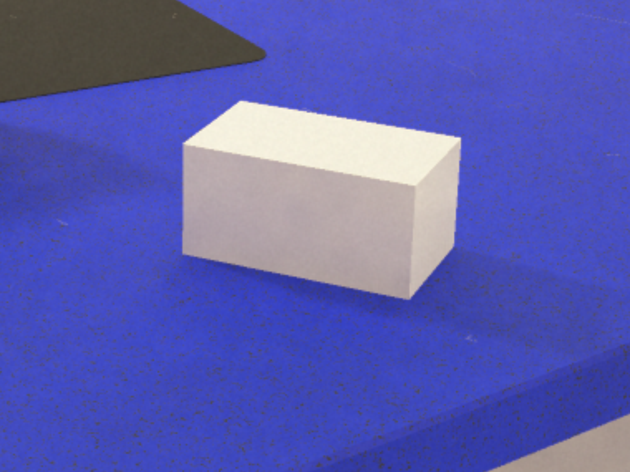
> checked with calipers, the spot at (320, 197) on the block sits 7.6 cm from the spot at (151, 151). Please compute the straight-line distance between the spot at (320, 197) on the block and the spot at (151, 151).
7.6 cm.
